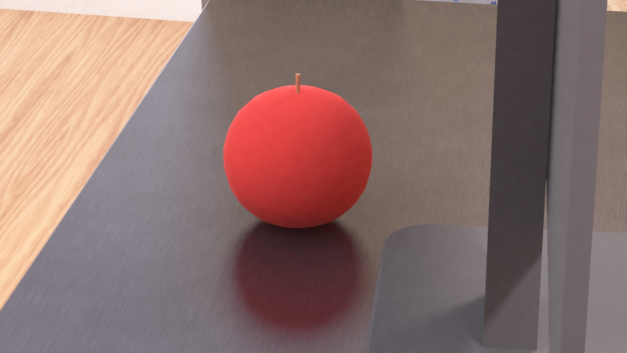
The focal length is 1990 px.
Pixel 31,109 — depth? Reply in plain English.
Pixel 31,109 sits 355.2 cm from the camera.
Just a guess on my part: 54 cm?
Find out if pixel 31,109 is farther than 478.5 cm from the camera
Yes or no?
no
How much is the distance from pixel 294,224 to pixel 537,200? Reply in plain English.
Between pixel 294,224 and pixel 537,200, the distance is 19.4 cm.
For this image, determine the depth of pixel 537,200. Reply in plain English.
The distance from the camera to pixel 537,200 is 89.3 cm.
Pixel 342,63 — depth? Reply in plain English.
The camera is separated from pixel 342,63 by 131 cm.
